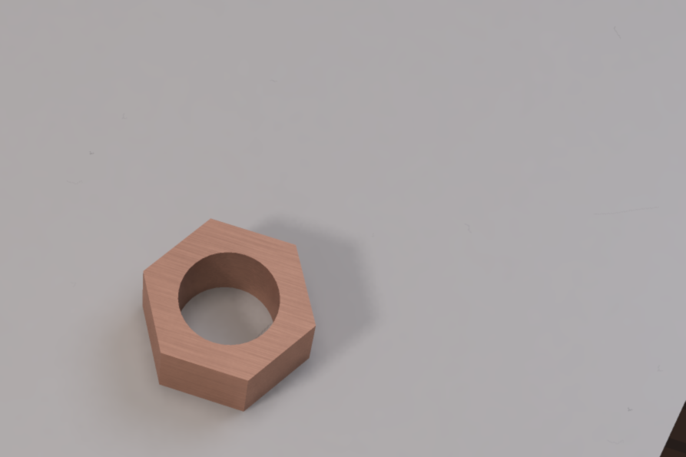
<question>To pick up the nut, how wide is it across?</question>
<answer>4.3 centimetres</answer>
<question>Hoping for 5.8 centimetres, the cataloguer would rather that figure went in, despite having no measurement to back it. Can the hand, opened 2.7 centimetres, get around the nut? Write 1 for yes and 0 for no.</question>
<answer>0</answer>
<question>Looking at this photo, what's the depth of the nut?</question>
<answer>54.5 centimetres</answer>
